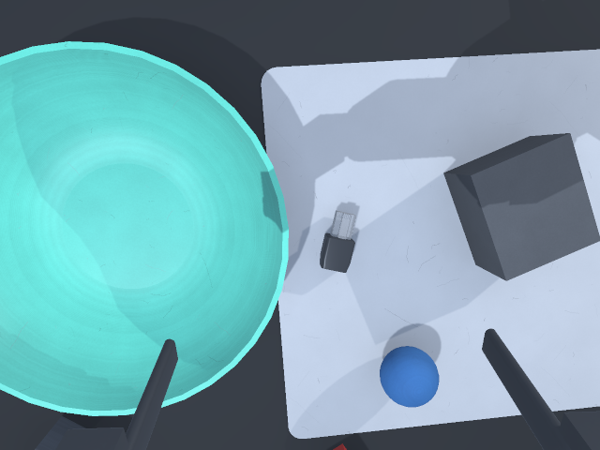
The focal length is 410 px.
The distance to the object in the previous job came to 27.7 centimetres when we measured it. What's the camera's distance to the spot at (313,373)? 26.8 centimetres
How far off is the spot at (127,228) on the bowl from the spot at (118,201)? 1.6 centimetres
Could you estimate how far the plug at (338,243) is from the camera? 24.1 centimetres
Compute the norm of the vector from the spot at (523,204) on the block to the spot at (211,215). 17.3 centimetres
